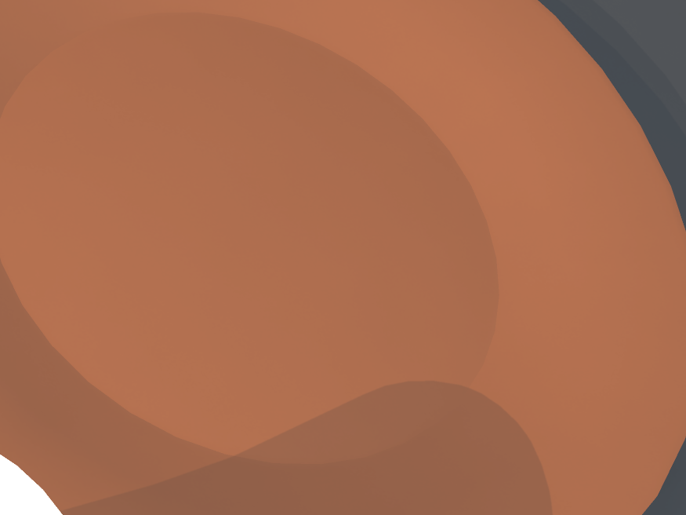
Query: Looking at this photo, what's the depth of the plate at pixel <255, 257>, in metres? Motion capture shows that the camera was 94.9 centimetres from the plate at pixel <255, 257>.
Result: 0.949 metres, as you mentioned.
